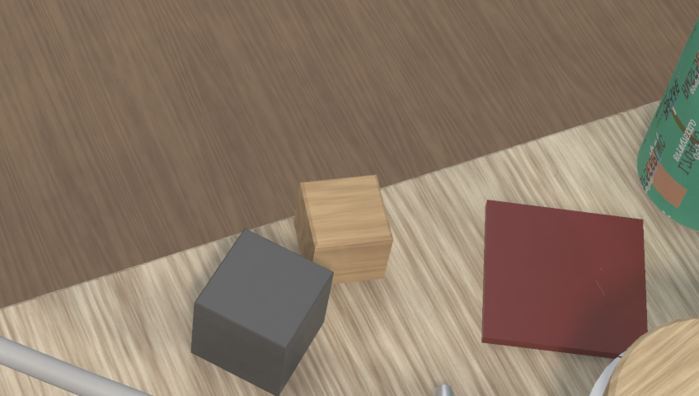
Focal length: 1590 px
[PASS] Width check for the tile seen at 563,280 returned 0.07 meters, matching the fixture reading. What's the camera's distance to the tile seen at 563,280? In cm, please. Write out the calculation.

Actual size ~ 7.0 cm (from the question)
Opposite edges: (484, 271), (645, 290)
Size in the image = sqrt((645 - 484)**2 + (290 - 271)**2) = 162 px
Distance = focal length * actual size / size in the image = 1590 * 7.0 / 162 = 68.7 cm
